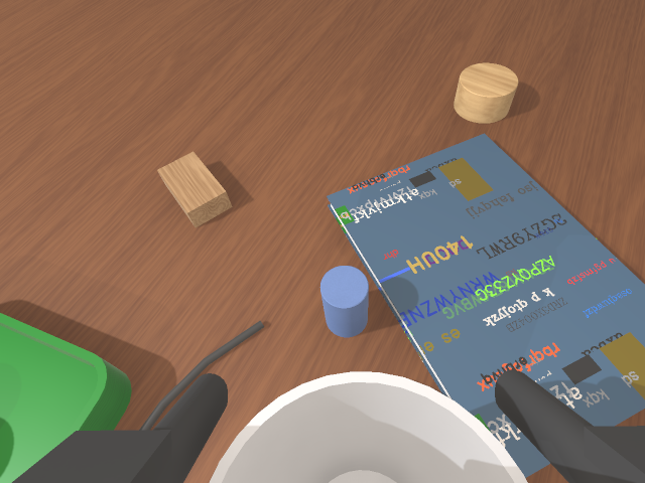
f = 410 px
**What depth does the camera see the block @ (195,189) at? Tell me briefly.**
About 28 centimeters from the camera.

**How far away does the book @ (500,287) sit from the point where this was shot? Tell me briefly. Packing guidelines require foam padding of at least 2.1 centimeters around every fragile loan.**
About 22.8 centimeters from the camera.

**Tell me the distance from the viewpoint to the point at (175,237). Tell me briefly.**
About 27.9 centimeters.

